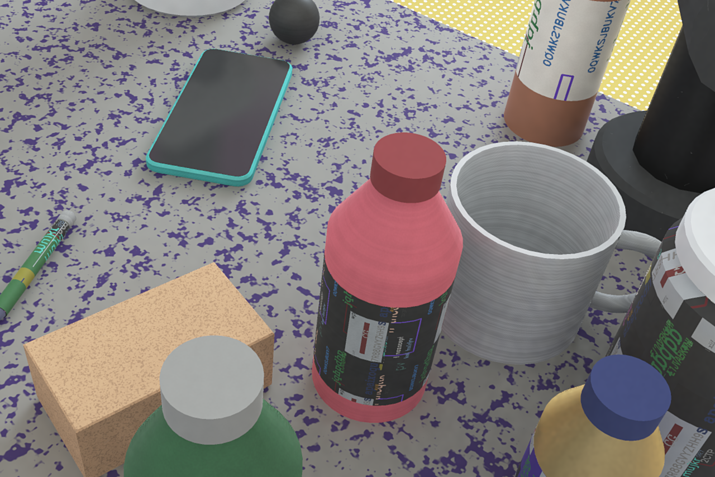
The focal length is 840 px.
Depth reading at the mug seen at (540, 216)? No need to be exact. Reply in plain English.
That's 50 centimeters.
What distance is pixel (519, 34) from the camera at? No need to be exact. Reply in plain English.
The depth is 224 centimeters.
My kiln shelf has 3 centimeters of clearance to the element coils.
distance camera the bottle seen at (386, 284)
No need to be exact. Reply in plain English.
Somewhere near 35 centimeters.
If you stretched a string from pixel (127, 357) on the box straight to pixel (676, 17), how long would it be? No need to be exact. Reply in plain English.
236 centimeters
